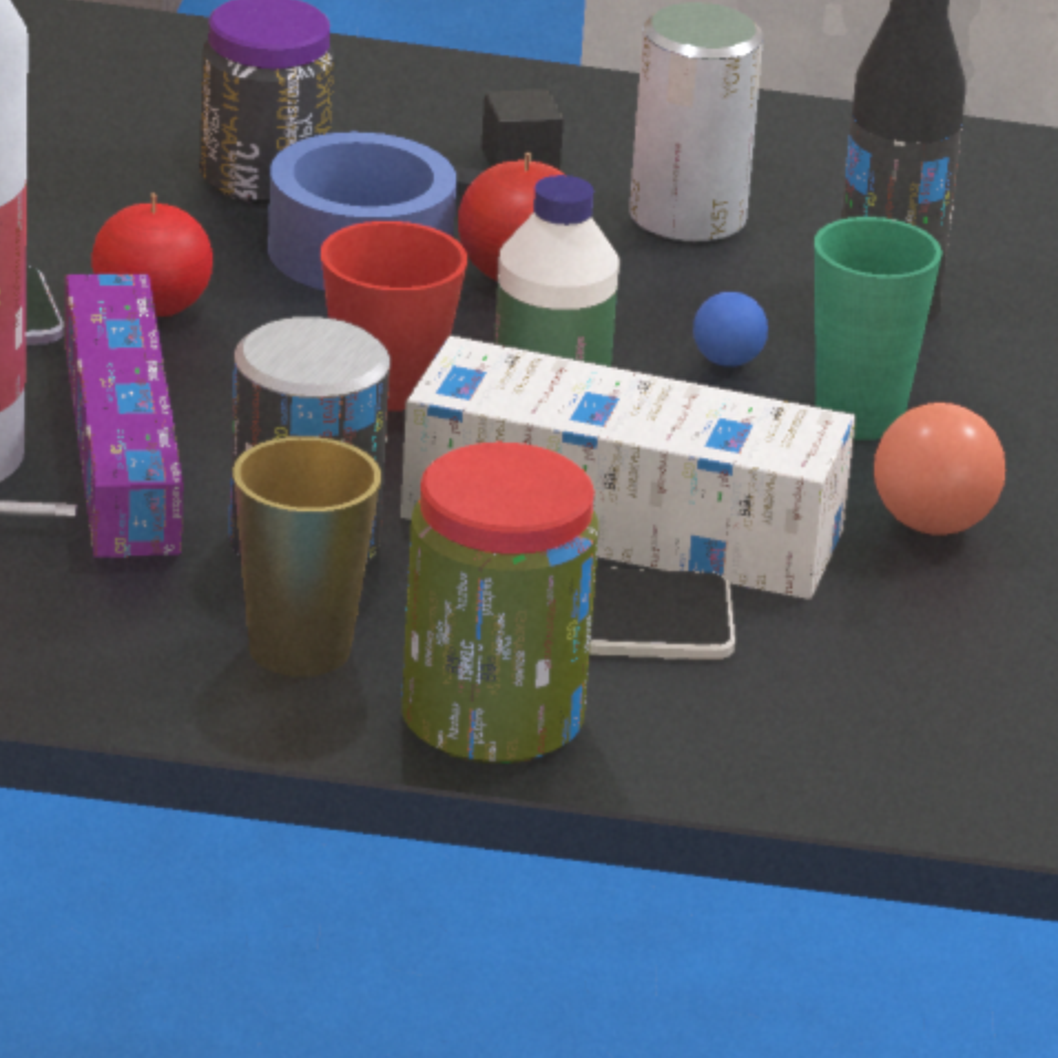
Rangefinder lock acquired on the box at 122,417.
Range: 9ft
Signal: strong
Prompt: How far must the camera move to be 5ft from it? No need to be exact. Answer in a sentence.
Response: Going by the figure you gave, it's 4ft.

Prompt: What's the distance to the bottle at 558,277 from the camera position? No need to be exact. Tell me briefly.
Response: 9ft from the camera.

